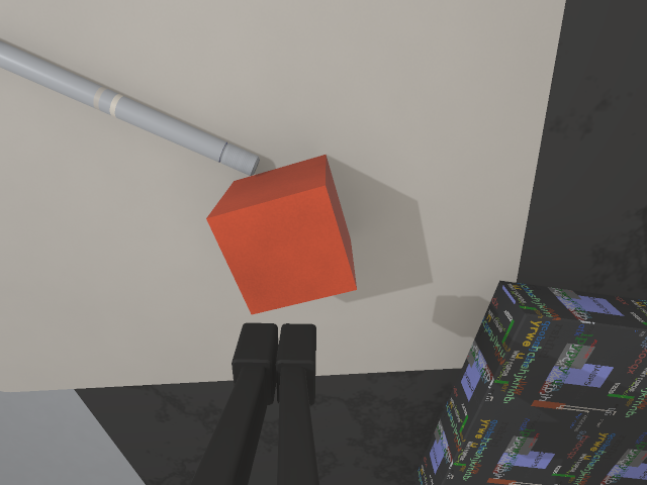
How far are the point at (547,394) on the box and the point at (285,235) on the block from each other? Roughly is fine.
~15 cm
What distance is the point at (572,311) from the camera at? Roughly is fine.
The point at (572,311) sits about 17 cm away.
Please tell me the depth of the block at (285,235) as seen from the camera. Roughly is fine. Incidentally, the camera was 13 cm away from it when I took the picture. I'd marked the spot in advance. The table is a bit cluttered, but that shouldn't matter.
I'll go with the given 13 cm.
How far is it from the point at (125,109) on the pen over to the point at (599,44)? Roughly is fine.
I get 18 cm.
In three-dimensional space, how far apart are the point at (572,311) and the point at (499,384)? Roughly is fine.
Straight line: 5 cm.
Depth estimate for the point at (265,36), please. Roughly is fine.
It's 14 cm away.
